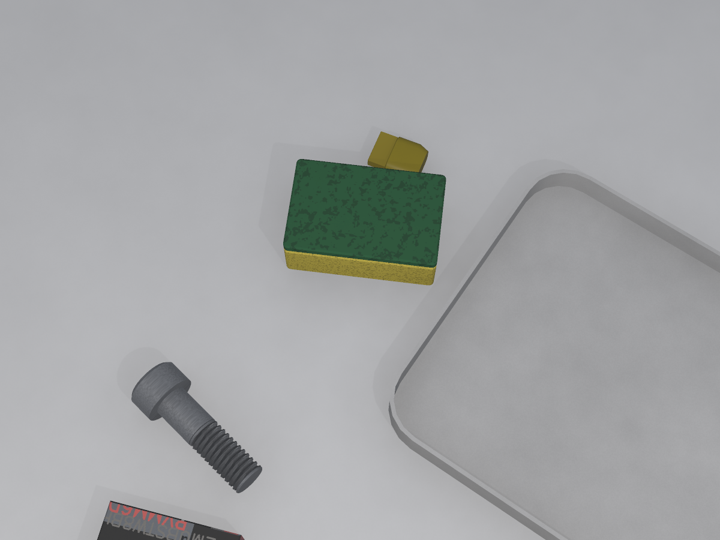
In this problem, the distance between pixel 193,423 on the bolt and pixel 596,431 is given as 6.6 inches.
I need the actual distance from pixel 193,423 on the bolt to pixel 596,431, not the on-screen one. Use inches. 6.6 inches
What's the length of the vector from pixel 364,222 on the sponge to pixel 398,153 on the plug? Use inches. 1.8 inches
